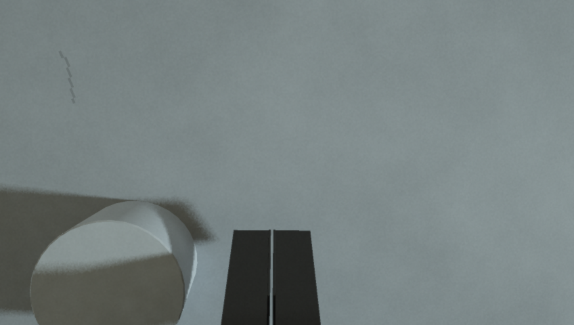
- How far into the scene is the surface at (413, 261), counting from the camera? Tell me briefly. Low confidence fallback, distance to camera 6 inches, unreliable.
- About 5.4 inches.
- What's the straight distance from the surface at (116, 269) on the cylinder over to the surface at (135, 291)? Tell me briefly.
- It comes to 0.3 inches.
